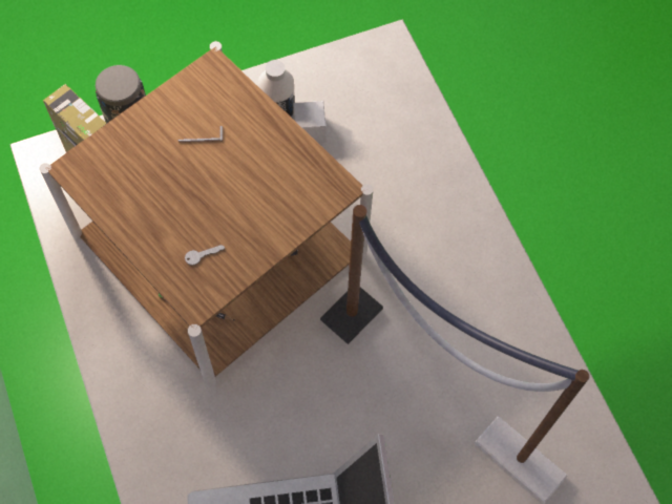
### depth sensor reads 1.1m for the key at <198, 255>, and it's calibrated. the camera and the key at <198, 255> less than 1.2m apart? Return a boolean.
True

